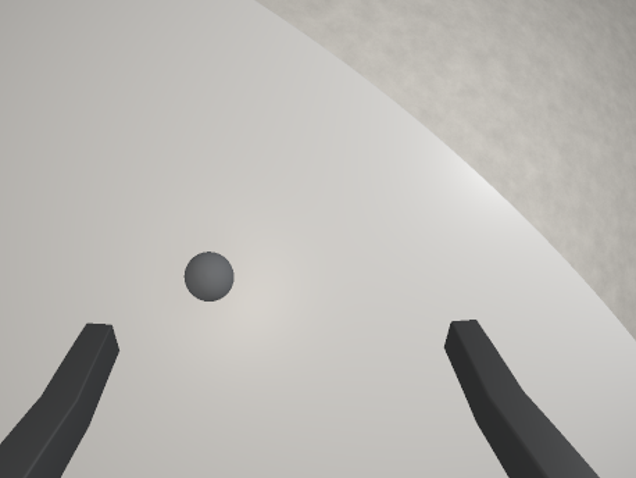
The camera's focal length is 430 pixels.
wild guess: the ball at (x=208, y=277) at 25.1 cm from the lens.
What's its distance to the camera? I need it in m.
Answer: 0.312 m
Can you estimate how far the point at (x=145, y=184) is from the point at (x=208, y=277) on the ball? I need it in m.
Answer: 0.112 m
